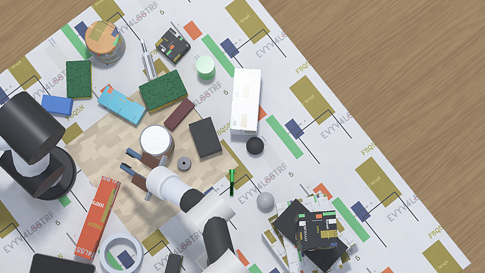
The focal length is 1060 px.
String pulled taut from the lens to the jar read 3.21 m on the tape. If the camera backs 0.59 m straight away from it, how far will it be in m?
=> 3.8 m
